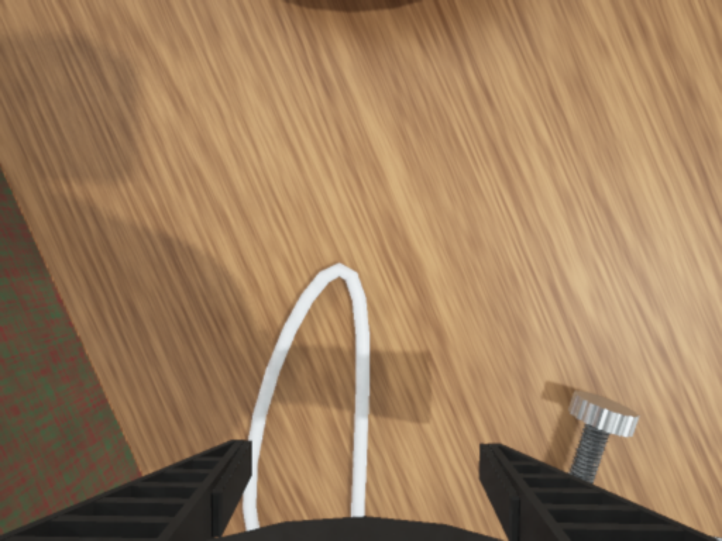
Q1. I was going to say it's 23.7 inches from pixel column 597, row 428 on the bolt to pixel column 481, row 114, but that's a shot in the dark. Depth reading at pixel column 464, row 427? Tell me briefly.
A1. Somewhere near 6.8 inches.

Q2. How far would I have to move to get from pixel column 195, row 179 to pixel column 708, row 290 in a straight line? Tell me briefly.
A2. The distance is about 6.8 inches.

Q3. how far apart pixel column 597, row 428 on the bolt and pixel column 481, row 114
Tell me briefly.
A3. Roughly 4.1 inches.

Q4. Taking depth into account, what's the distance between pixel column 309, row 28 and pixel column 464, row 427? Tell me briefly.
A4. They're about 5.6 inches apart.

